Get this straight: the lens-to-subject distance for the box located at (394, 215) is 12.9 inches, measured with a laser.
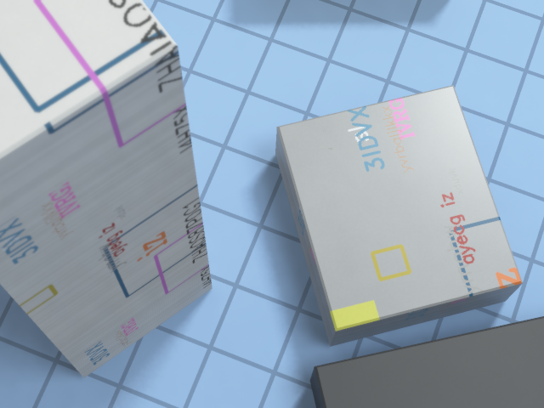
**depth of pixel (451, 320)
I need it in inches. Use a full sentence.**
The depth of pixel (451, 320) is 13.5 inches.

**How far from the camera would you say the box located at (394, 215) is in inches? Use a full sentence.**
The box located at (394, 215) has a depth from the camera of 12.9 inches.

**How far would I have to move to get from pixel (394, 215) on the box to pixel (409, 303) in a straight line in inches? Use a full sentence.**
Measured point to point, pixel (394, 215) on the box and pixel (409, 303) are 1.1 inches apart.

